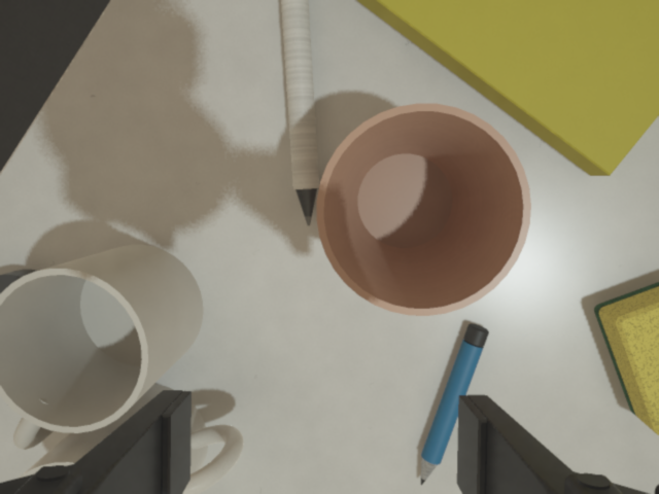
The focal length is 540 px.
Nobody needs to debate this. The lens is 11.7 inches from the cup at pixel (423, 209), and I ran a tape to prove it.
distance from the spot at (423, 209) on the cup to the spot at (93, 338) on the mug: 8.1 inches
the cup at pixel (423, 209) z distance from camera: 11.7 inches
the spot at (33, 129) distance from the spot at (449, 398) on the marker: 11 inches
